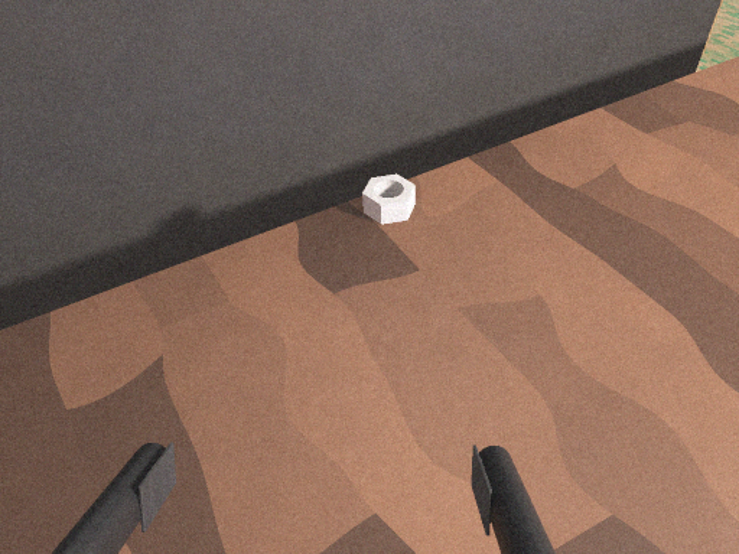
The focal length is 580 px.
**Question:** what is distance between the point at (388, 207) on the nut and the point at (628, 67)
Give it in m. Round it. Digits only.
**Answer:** 0.59

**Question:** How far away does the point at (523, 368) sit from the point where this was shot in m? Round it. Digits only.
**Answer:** 0.31

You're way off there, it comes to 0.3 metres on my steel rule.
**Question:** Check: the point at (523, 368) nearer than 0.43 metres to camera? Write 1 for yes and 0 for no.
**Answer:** 1

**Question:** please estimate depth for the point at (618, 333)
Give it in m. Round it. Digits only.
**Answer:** 0.31

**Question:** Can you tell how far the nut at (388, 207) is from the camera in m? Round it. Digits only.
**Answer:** 0.38

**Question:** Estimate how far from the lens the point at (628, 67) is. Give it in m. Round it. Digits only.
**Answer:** 0.78

